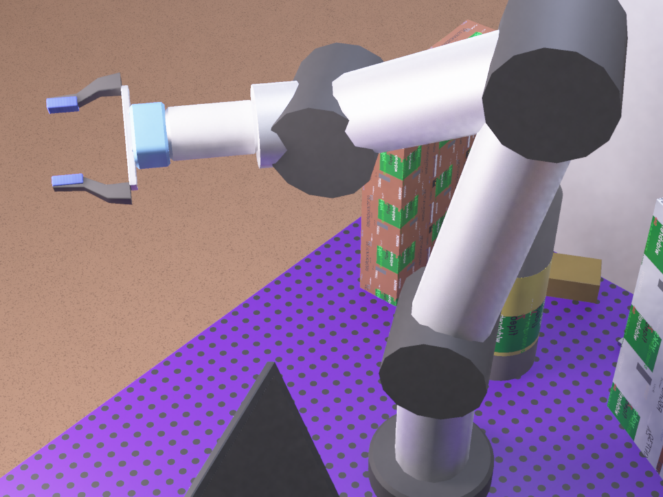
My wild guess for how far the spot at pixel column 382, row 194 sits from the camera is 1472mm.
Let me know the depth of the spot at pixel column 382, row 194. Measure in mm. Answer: 1270
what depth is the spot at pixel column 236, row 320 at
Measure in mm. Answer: 1348
